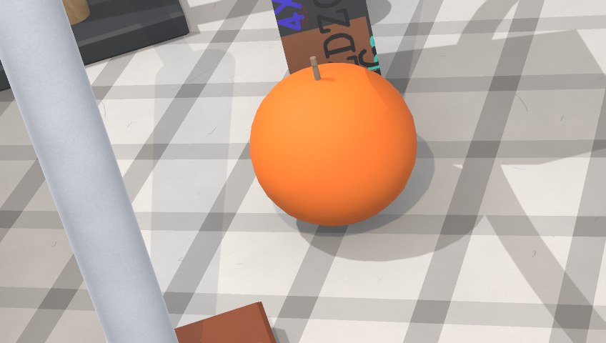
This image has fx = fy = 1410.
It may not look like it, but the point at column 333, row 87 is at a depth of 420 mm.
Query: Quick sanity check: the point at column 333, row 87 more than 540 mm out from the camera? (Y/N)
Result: N
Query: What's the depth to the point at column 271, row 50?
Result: 546 mm
